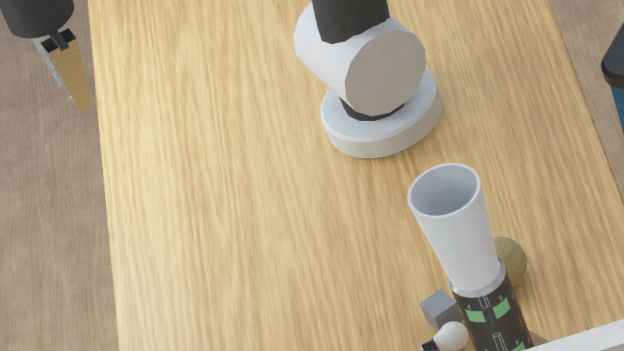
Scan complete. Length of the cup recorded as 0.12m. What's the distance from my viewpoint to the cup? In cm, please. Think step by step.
Actual size ≈ 12.0 cm, as given
Endpoints: (438, 165), (466, 289)
Apparent size = √((466 - 438)² + (289 - 165)²) = 127 px
Focal length ≈ 1990 px
Distance = focal length × actual size / apparent size = 1990 × 12.0 / 127 = 188.0 cm
